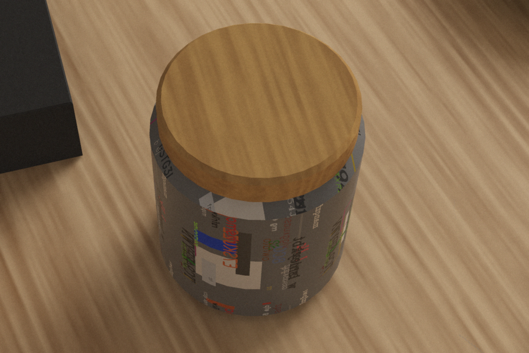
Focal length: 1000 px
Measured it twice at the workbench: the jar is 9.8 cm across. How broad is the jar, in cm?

9.8 cm.

